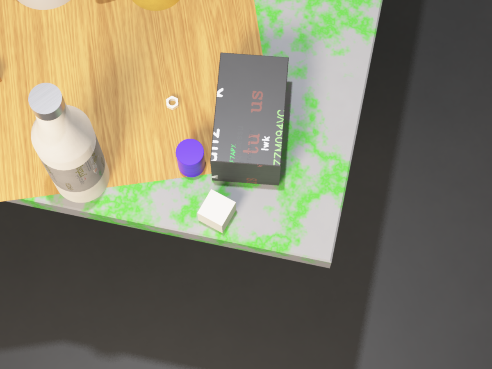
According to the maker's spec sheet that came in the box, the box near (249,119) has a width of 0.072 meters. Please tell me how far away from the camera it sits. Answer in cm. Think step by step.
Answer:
Real span = 7.2 cm, as given
Opposite edges: (214, 116), (283, 121)
Apparent span = √((283 - 214)² + (121 - 116)²) = 69 px
Focal length ≈ 1120 px
Distance from the camera = focal length × real span / apparent span = 1120 × 7.2 / 69 = 116.9 cm
